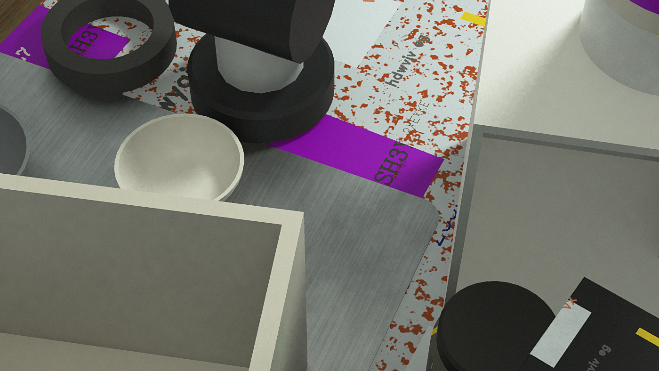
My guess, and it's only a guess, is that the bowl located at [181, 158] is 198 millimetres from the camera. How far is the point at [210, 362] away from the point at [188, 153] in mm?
183
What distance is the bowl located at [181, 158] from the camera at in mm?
838
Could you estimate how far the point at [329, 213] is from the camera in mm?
811
